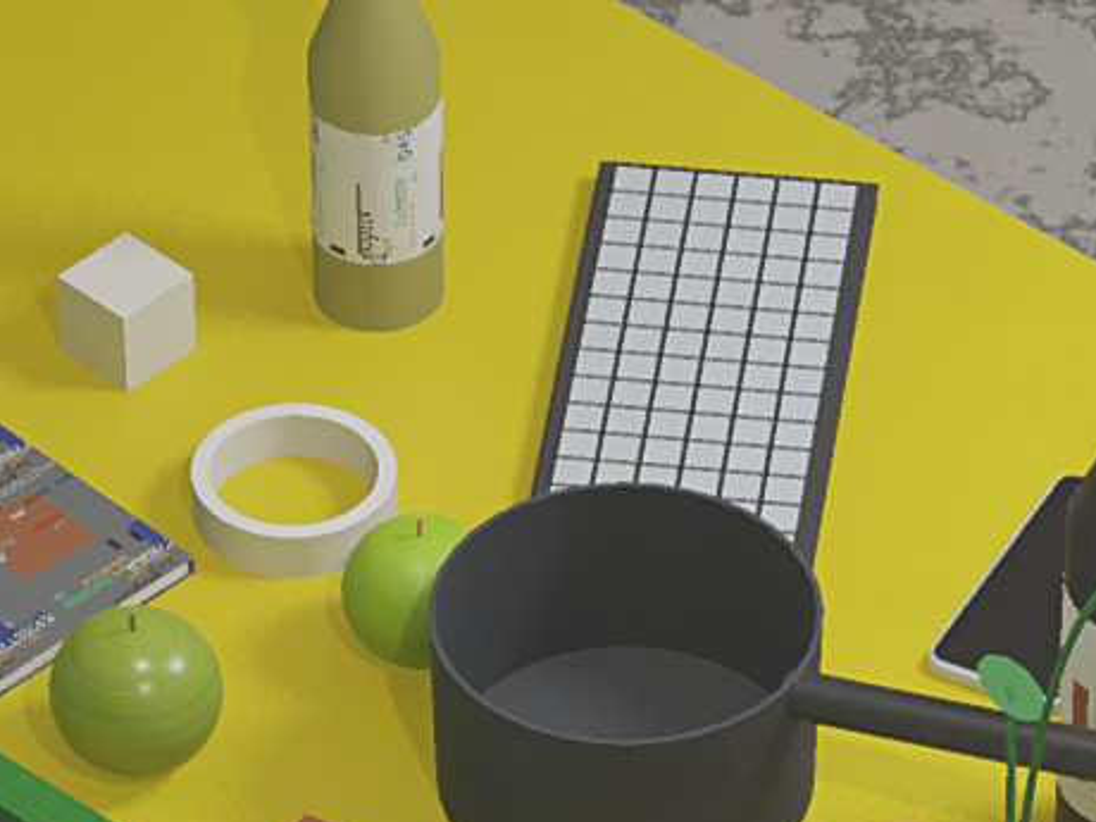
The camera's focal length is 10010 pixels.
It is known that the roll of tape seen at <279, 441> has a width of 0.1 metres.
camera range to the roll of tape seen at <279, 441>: 5 metres.
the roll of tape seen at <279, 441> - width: 0.1 metres.
